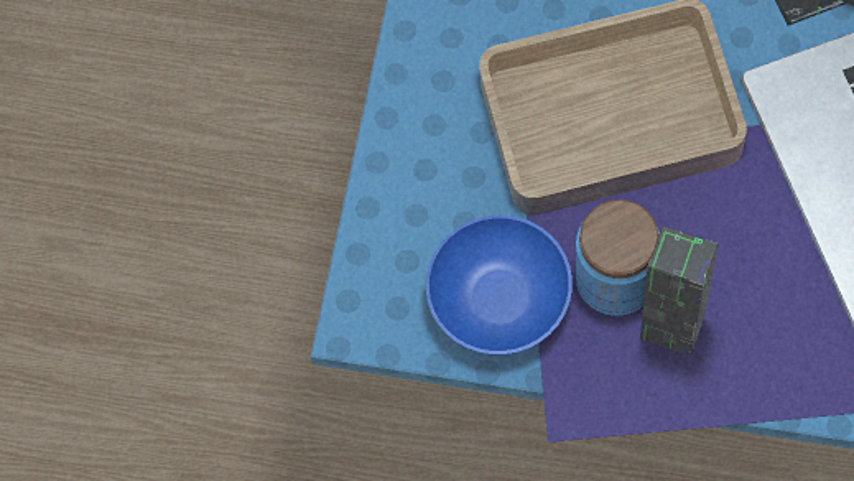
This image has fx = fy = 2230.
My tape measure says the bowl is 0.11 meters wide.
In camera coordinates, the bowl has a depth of 1.72 meters.
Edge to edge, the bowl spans 0.11 meters.
